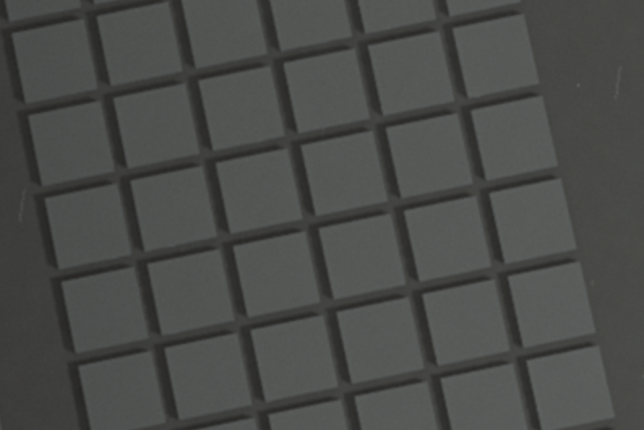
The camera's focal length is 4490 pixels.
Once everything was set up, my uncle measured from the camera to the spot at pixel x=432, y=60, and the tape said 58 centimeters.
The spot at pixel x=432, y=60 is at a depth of 58 centimeters.
